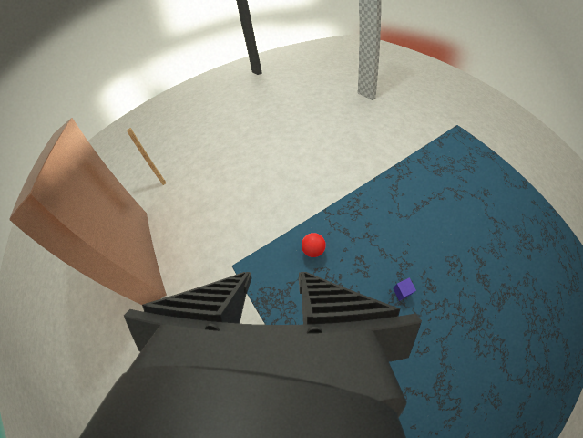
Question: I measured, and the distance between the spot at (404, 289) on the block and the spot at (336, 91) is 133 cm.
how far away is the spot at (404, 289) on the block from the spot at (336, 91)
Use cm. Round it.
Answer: 133

